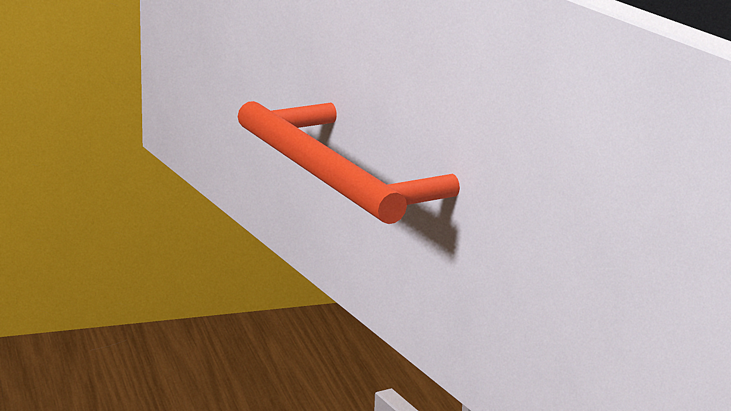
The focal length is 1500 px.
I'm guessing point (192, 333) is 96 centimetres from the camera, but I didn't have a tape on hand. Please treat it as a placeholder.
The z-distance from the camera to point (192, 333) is 133 centimetres.
